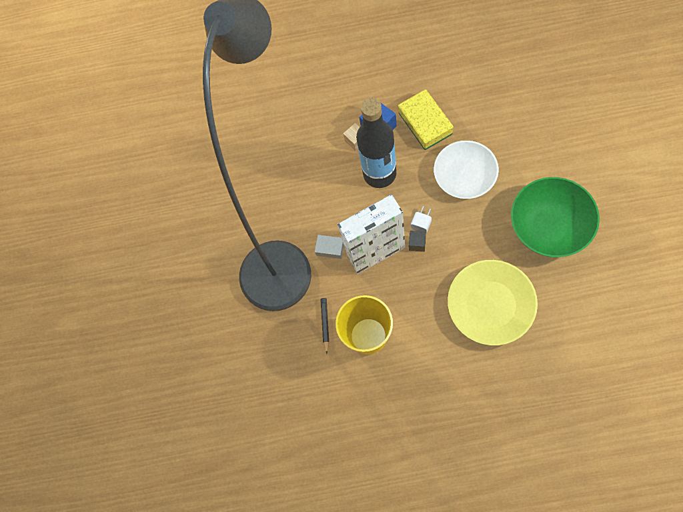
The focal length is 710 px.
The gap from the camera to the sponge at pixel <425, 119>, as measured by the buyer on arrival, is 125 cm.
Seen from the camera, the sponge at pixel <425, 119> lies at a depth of 125 cm.
